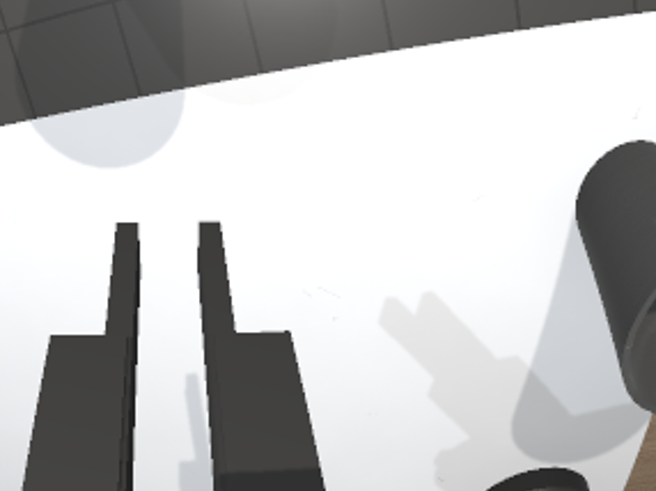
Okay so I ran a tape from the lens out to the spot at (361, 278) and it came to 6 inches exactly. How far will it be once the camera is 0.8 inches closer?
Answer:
5.2 inches.
